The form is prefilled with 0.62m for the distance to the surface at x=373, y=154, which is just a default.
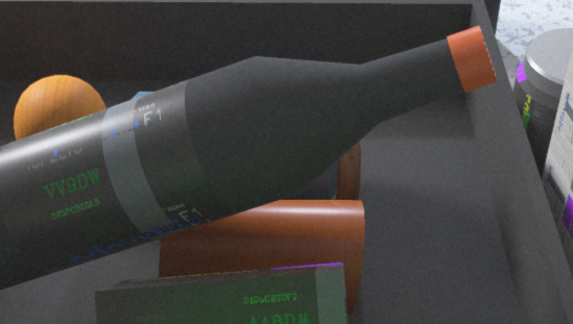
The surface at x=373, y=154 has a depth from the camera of 0.73m.
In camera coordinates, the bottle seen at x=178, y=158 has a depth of 0.5m.
